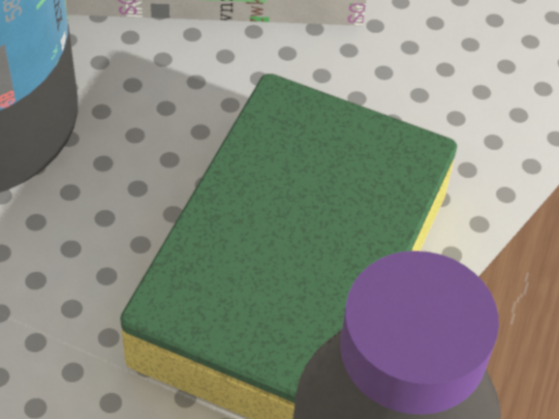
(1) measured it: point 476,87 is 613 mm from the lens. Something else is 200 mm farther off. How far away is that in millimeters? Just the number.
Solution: 813
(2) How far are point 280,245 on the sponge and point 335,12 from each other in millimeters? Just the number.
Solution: 152
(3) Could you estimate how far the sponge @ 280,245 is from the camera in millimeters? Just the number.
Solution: 516
